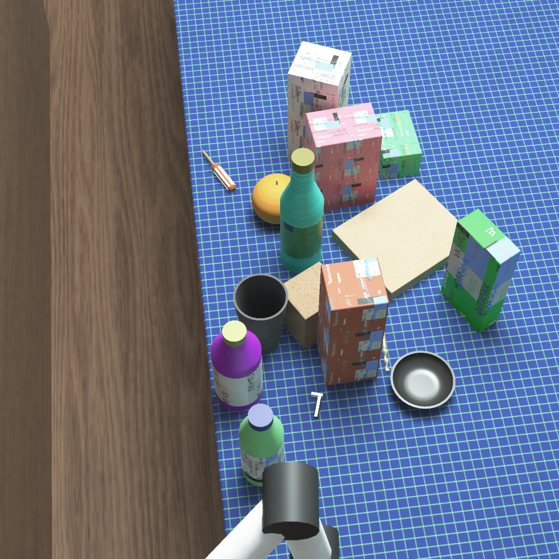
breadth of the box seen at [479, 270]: 9 cm
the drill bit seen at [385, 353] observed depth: 143 cm
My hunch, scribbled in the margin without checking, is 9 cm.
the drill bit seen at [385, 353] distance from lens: 143 cm
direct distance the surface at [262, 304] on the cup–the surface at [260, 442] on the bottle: 25 cm
